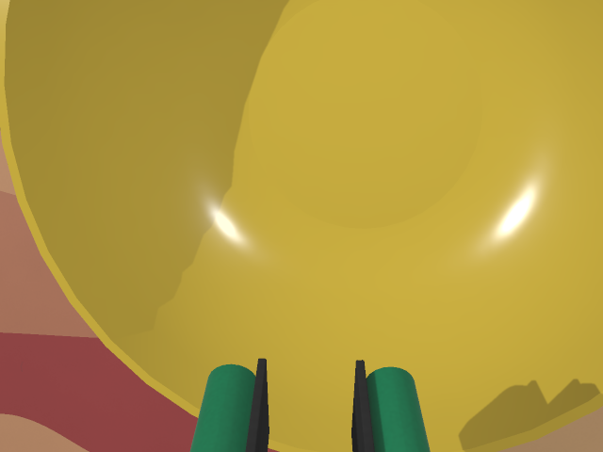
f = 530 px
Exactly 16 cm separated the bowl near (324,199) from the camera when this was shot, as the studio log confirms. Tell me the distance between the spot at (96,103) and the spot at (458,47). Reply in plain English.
It comes to 9.9 cm.
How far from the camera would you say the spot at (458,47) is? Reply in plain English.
14.2 cm from the camera.
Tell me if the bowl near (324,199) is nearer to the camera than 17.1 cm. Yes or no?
Yes.
